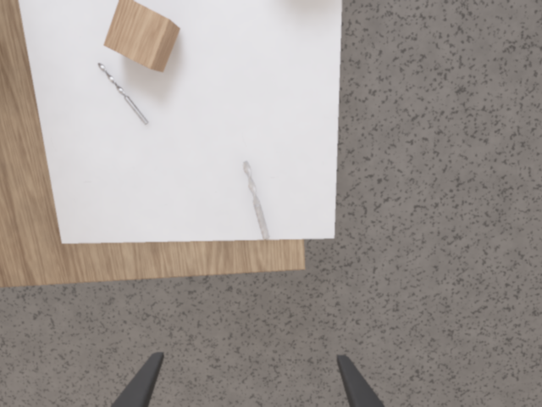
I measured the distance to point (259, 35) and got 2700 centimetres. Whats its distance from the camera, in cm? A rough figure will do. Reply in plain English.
About 35 centimetres, going by the photo. Is 2700 centimetres a typo?
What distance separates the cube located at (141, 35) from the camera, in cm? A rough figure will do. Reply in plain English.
Estimated at 30 centimetres.
